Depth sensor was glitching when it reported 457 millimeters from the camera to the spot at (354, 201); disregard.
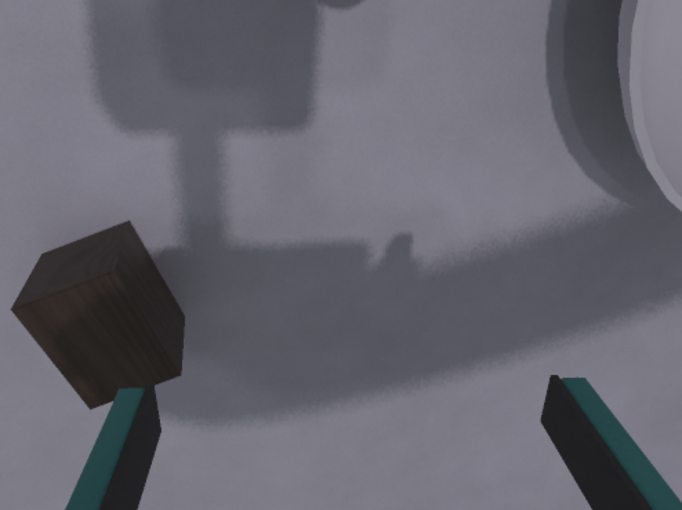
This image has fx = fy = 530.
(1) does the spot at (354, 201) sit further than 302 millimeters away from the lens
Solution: no
